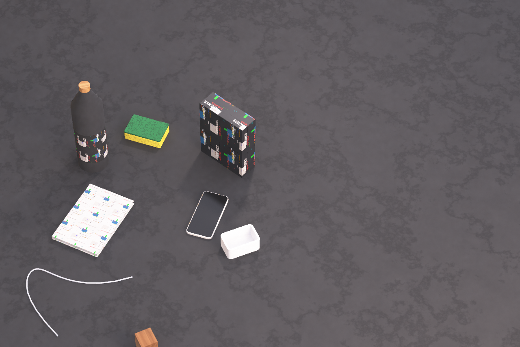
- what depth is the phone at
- 3.72m.
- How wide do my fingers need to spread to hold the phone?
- 0.07m.
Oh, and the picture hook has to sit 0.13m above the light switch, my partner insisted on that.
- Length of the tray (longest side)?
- 0.11m.
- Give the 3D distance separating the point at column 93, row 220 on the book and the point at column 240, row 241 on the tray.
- 0.41m.
